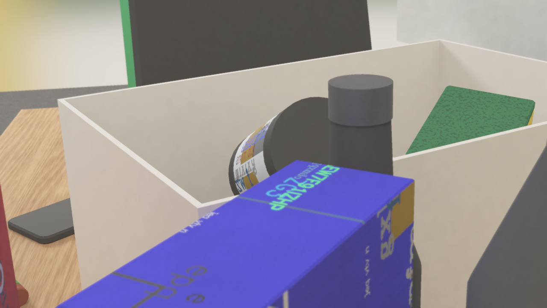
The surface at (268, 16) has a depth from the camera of 46 inches.
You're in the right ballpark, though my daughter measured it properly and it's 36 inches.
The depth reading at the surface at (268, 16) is 36 inches.
